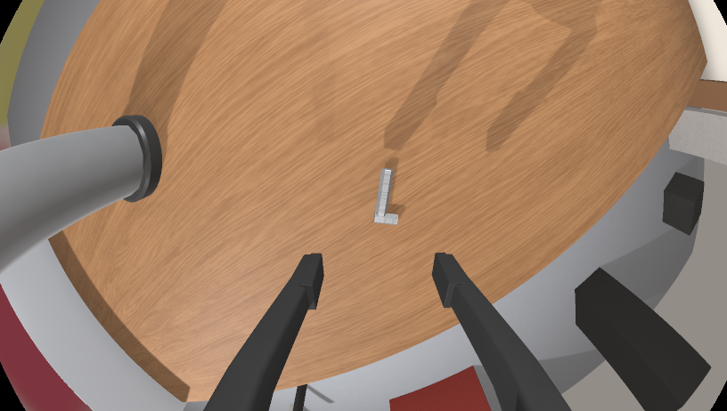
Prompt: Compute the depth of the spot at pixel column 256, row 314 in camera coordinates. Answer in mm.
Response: Roughly 240 mm.

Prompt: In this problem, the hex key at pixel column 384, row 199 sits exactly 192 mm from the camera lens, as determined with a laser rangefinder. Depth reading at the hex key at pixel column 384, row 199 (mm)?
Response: The camera is 192 mm from the hex key at pixel column 384, row 199.

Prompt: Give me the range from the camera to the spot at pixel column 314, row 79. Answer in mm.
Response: 170 mm.

